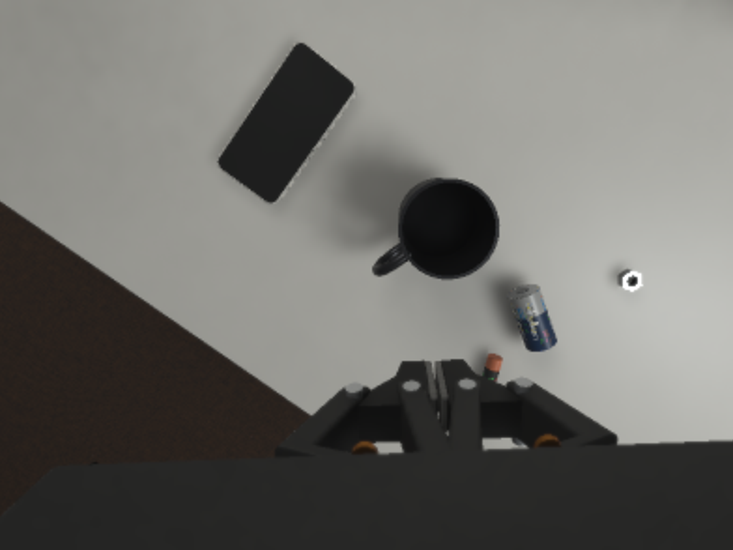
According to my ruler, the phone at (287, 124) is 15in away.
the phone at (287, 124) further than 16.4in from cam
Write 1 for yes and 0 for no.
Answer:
0
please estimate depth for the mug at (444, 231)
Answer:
~15.6in.
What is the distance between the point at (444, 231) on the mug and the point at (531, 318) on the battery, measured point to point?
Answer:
~4.9in.
